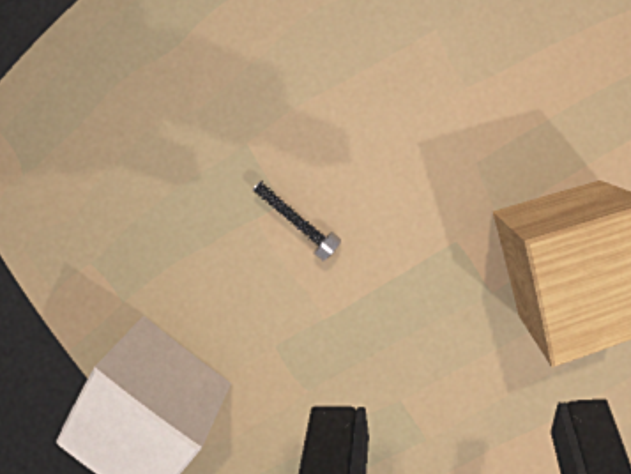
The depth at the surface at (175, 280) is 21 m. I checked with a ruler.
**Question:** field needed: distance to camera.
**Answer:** Roughly 21 centimeters. The 21 m figure must have the wrong number or unit.

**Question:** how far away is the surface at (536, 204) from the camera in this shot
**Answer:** Looks like 18 centimeters.

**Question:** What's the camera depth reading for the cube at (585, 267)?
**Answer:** 14 centimeters or so.

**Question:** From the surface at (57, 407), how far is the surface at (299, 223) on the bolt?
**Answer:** Close to 17 centimeters.

